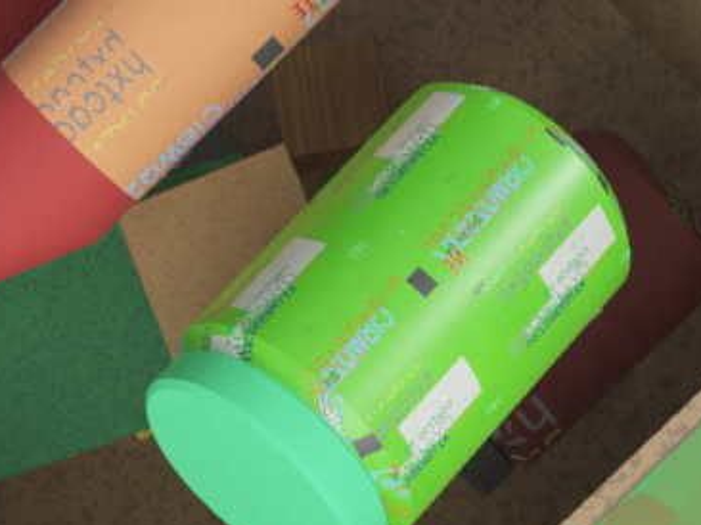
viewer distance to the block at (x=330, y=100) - 90.2 cm.
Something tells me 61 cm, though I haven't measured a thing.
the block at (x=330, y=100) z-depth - 90.2 cm.
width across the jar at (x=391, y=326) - 7.7 cm.
